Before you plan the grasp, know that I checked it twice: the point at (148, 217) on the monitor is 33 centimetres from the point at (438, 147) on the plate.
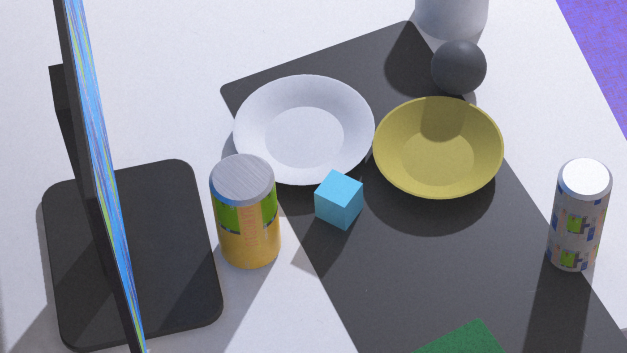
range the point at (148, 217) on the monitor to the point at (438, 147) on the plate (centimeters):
33
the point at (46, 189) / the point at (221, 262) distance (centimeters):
21.8
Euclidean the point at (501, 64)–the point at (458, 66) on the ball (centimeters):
9.5
